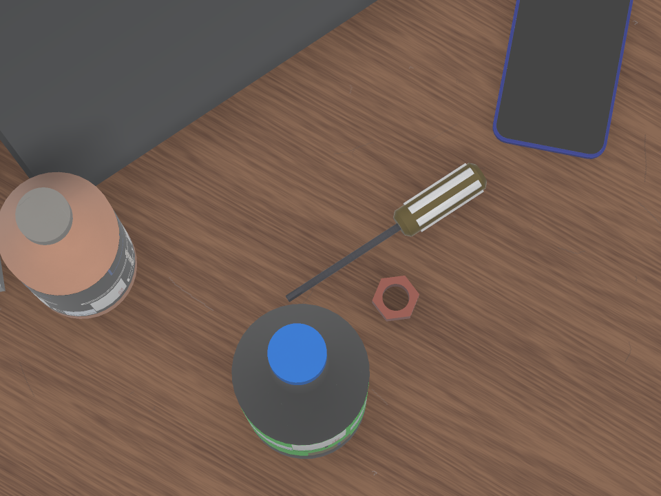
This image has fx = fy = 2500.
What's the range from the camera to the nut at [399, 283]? about 156 centimeters
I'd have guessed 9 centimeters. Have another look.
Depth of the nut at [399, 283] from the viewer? about 156 centimeters
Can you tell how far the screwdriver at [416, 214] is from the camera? about 156 centimeters
